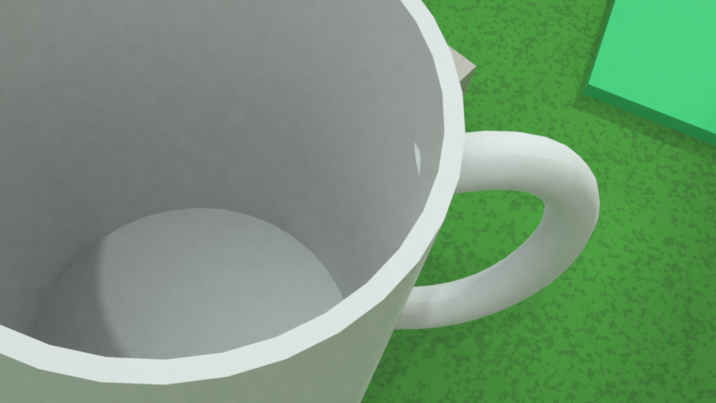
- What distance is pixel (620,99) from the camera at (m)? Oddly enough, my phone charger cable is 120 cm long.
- 0.267 meters.
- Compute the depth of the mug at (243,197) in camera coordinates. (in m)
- 0.224 meters.
